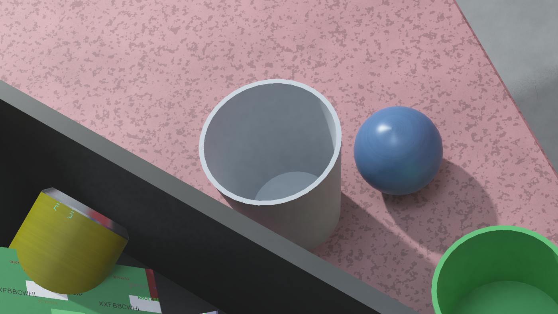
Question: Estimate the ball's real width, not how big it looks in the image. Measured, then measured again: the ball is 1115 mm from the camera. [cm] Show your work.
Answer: Distance = 111.5 cm, as given
Edges: (353, 150), (443, 150)
Span in the image = 443 - 353 = 90 px
Focal length ≈ 1480 px
Actual span = distance · span in the image / focal length = 111.5 · 90 / 1480 = 6.8 cm
